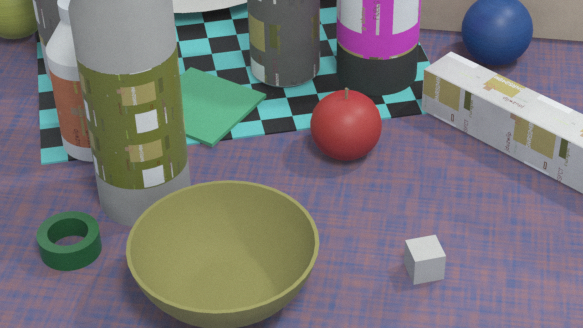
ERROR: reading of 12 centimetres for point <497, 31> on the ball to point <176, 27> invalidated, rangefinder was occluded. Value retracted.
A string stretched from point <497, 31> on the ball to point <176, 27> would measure 32.2 centimetres.
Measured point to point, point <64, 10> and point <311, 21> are 23.1 centimetres apart.
